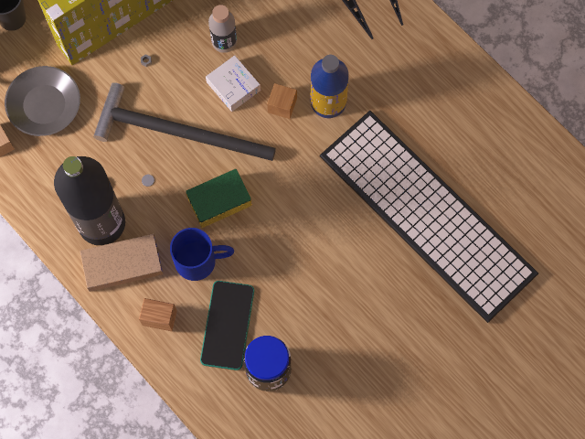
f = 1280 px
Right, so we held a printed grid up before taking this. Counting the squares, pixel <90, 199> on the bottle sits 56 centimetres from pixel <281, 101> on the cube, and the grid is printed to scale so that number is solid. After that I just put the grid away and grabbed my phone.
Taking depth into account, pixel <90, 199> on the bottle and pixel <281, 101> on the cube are 56 centimetres apart.
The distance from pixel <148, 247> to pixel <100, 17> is 54 centimetres.
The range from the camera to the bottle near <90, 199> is 262 centimetres.
